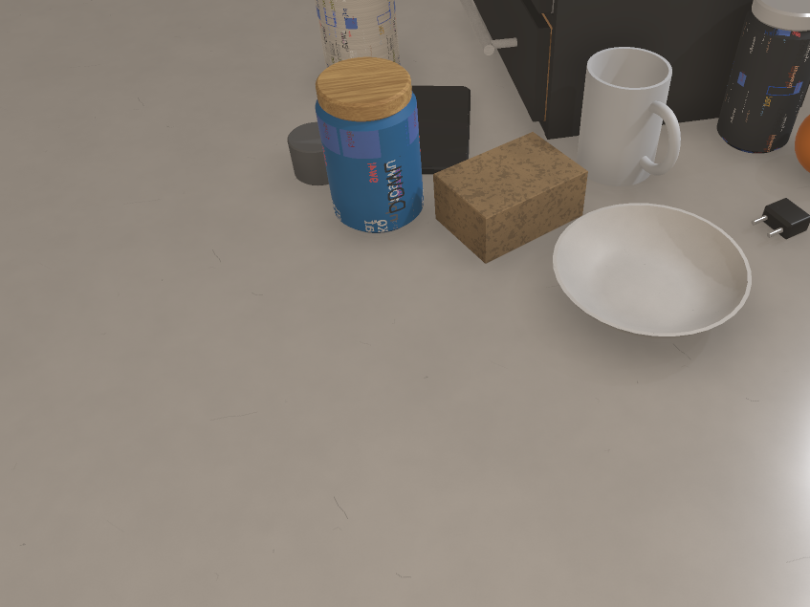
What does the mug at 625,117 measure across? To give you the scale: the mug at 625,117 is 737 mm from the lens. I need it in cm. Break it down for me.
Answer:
Depth = 73.7 cm (as stated)
Endpoints: (581, 112), (677, 122)
Size in the image = sqrt((677 - 581)^2 + (122 - 112)^2) = 97 px
Focal length ≈ 760 px
Physical size = depth * size in the image / focal length = 73.7 * 97 / 760 = 9.4 cm
